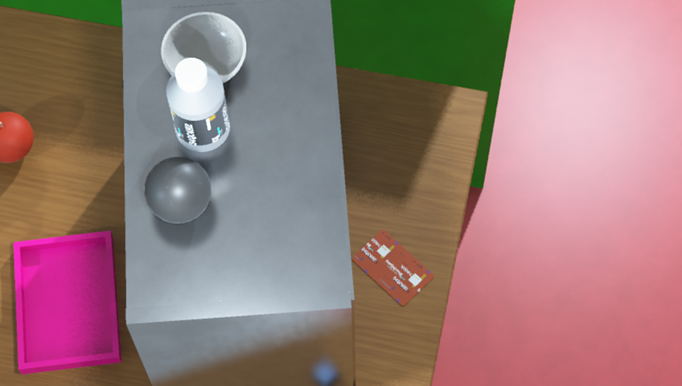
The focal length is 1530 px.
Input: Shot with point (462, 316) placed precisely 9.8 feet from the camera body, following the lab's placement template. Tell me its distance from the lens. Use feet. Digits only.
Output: 9.8
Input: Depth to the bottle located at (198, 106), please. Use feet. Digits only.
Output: 5.3
